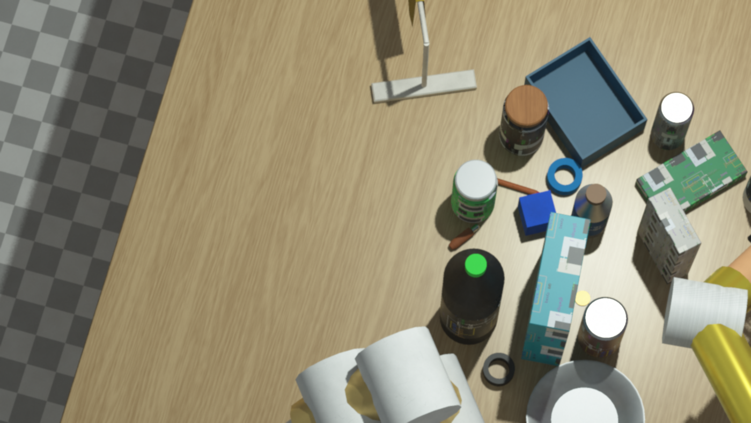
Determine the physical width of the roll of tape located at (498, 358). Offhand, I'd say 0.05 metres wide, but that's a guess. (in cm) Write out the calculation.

Depth ≈ 420.6 cm
Opposite edges: (483, 369), (514, 369)
Size in pixels = 514 - 483 = 31 px
Focal length ≈ 2820 px
True size = depth · size in pixels / focal length = 420.6 · 31 / 2820 = 4.6 cm
